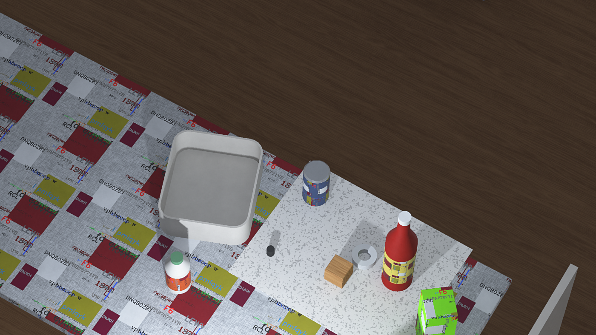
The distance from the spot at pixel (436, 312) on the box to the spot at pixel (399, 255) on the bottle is 0.6 ft.
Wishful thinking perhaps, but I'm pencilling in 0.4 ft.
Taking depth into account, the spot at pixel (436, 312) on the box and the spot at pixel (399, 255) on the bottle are 0.6 ft apart.
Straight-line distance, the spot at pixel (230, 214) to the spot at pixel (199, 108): 4.1 ft.
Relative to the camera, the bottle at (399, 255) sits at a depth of 14.9 ft.
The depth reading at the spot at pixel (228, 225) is 15.4 ft.
